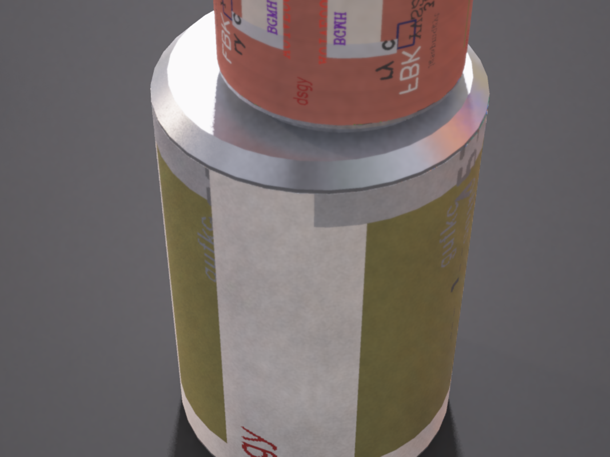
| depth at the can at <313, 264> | 24.3 centimetres |
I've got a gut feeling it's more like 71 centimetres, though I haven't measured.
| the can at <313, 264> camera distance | 24.3 centimetres |
